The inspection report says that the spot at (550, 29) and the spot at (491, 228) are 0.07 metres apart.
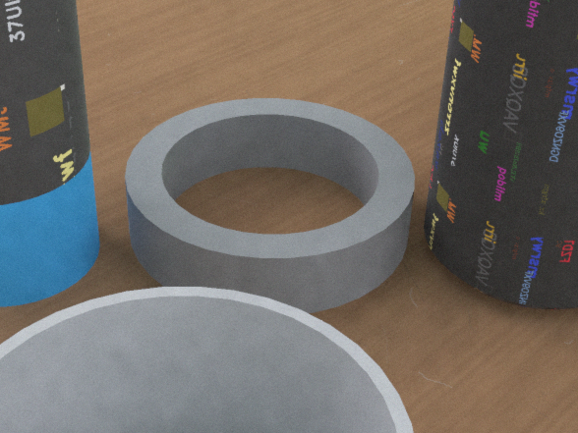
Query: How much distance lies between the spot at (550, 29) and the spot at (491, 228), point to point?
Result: 0.07 metres
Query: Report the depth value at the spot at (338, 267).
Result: 0.324 metres
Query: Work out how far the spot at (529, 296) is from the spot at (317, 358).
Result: 0.143 metres
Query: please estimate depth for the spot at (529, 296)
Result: 0.326 metres
